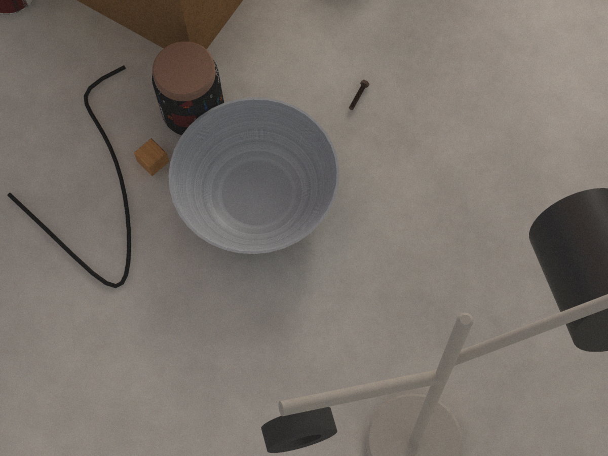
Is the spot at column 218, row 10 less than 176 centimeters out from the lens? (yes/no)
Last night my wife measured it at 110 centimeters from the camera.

Yes

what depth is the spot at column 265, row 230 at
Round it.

105 centimeters from the camera.

